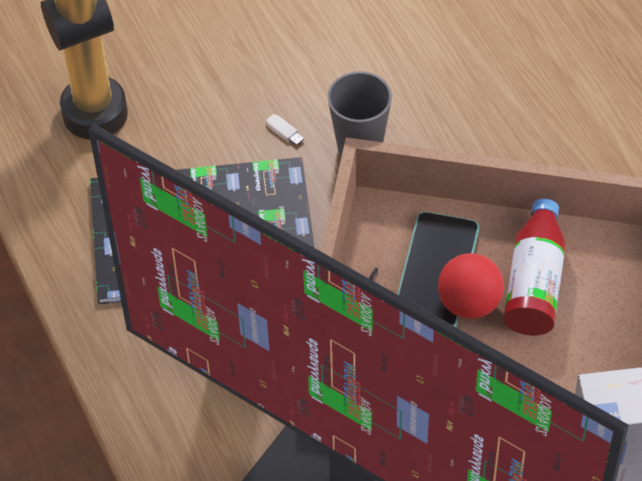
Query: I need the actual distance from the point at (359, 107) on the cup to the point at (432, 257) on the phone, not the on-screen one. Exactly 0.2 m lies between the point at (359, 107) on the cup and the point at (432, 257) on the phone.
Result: 0.2 m
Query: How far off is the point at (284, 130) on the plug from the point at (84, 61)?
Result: Approx. 0.24 m
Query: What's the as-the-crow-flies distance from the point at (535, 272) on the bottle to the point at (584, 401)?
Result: Approx. 0.53 m
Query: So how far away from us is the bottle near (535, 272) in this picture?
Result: Approx. 2.04 m
